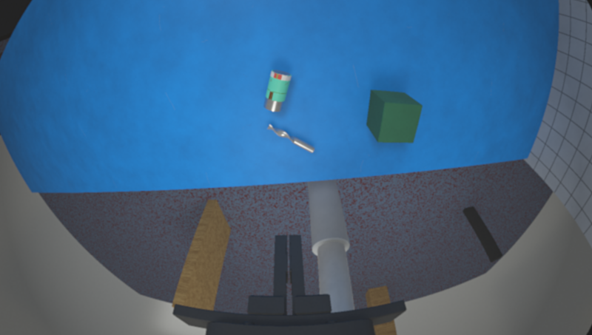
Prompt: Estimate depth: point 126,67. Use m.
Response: Its depth is about 0.231 m.

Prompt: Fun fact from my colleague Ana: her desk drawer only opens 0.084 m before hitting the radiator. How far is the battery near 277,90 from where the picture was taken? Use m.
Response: The battery near 277,90 sits about 0.248 m away.

